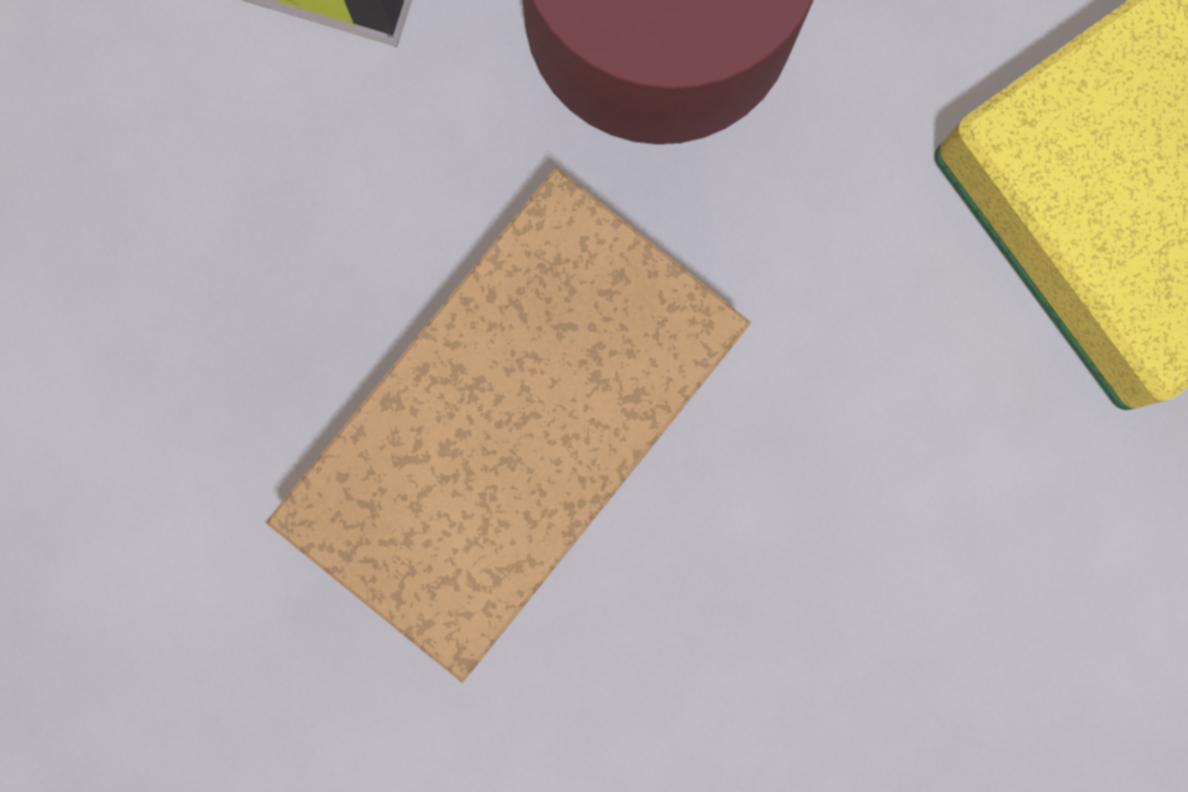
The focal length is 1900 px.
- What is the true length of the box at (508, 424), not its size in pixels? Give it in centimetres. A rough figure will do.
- 9 centimetres
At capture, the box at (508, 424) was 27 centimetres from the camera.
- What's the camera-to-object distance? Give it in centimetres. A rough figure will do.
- 27 centimetres
